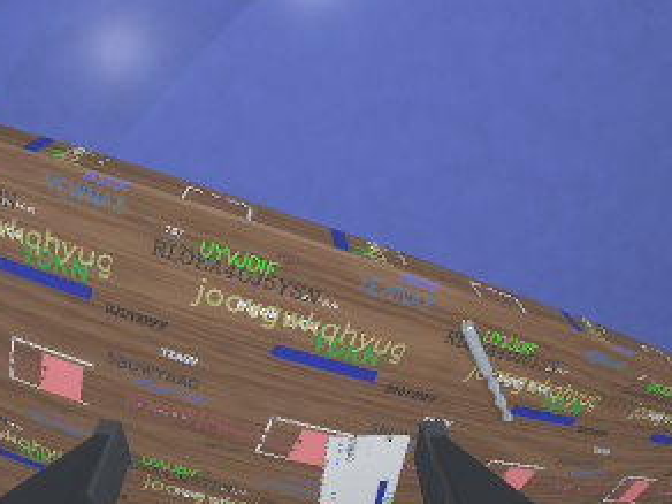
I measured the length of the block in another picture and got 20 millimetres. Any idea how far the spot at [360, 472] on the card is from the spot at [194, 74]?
893 millimetres.
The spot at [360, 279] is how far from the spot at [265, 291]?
48 millimetres.
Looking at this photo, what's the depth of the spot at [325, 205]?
1123 millimetres.
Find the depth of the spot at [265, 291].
248 millimetres.
